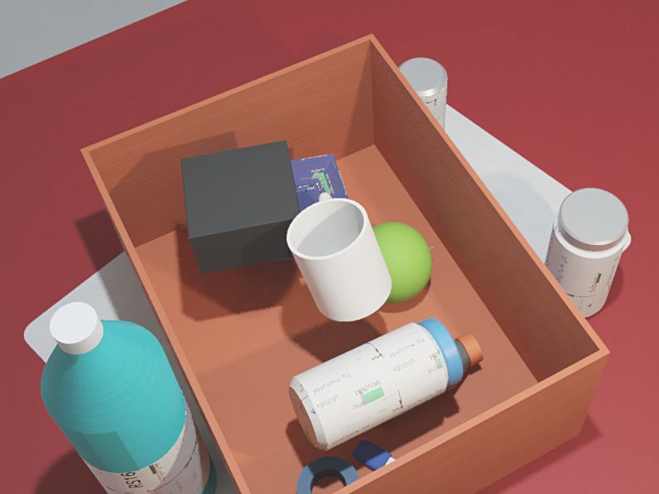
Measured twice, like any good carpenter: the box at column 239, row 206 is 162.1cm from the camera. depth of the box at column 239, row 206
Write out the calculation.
Distance = 162.1 cm (your figure)
So the depth is 162.1 cm.
